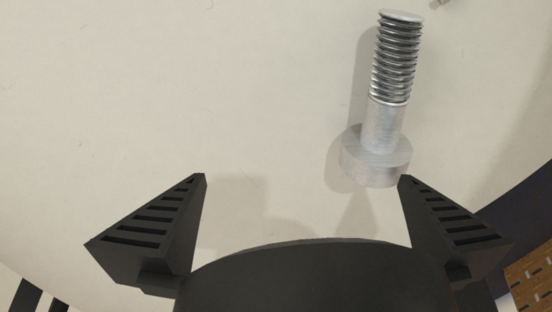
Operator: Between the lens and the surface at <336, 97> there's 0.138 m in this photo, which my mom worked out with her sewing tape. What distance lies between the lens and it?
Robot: 0.138 m
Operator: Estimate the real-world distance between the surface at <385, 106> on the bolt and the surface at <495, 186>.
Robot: roughly 0.163 m
